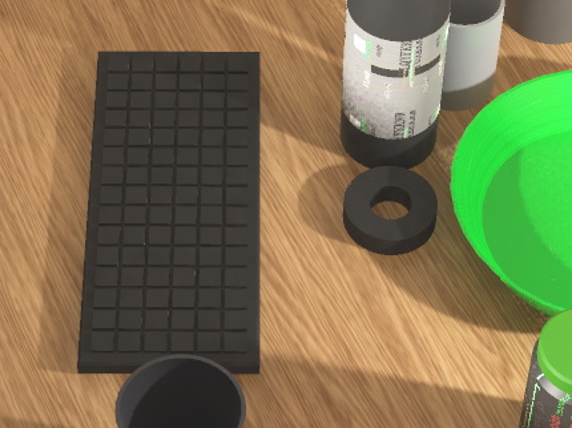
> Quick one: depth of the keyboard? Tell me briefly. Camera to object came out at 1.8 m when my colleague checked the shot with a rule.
According to the information above, 1.8 m.
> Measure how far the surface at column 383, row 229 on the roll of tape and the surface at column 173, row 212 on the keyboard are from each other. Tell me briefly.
0.2 m
